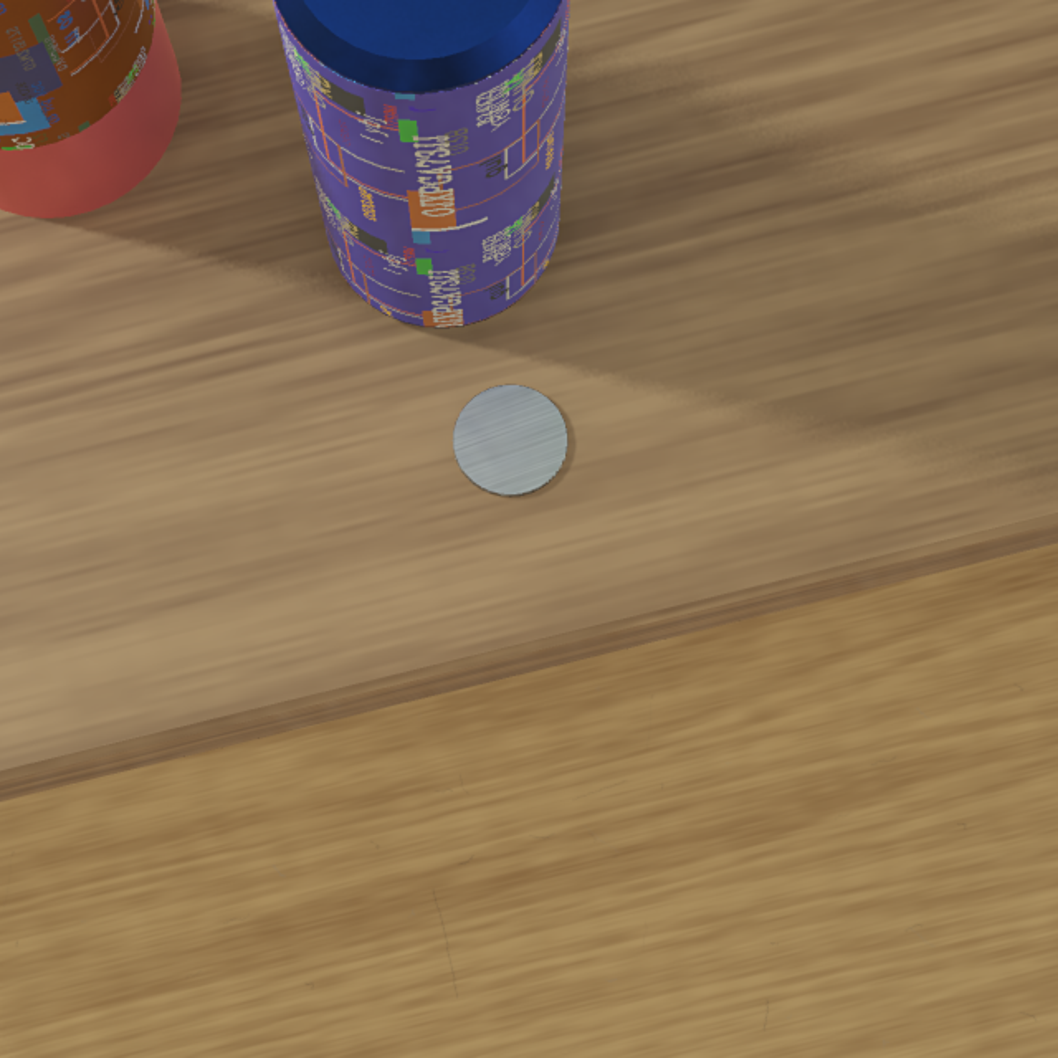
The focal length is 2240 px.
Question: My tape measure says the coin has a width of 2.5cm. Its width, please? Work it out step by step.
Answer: Actual size ≈ 2.5 cm (as stated)
So the width is 2.5 cm.
